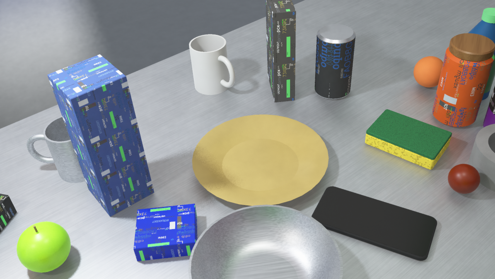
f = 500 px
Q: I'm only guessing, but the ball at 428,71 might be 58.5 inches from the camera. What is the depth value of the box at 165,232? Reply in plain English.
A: The box at 165,232 sits about 26.1 inches away.
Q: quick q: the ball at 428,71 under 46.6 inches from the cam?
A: yes
